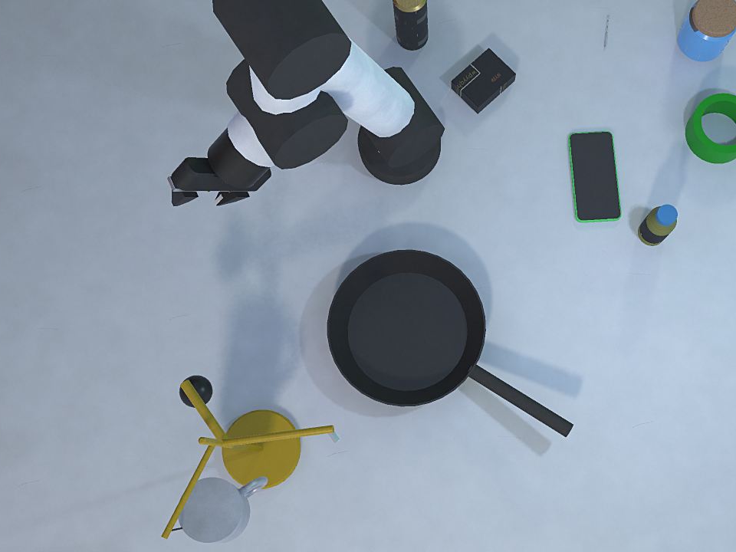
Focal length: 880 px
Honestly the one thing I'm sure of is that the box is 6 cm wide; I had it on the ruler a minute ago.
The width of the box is 6 cm.
